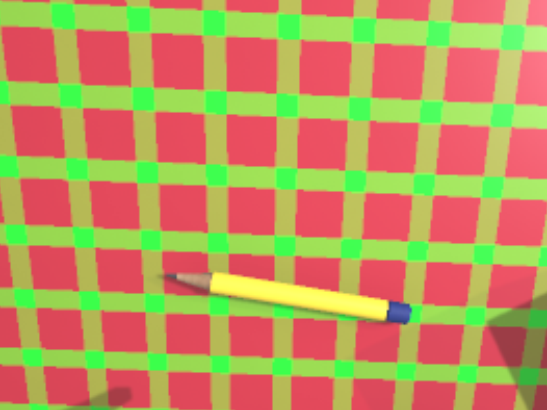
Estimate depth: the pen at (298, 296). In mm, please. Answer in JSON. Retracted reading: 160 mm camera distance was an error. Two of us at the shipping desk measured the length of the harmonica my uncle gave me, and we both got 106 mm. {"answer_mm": 205}
